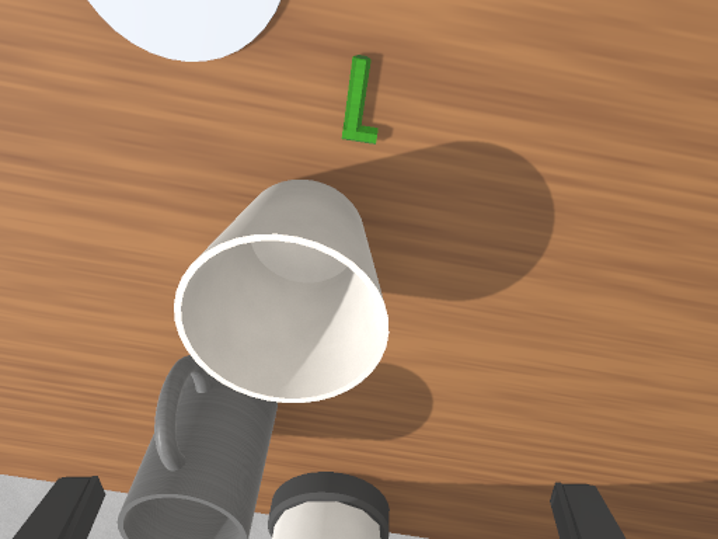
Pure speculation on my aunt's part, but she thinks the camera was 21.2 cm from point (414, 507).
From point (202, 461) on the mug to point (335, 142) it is 17.6 cm.
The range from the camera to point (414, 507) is 44.1 cm.
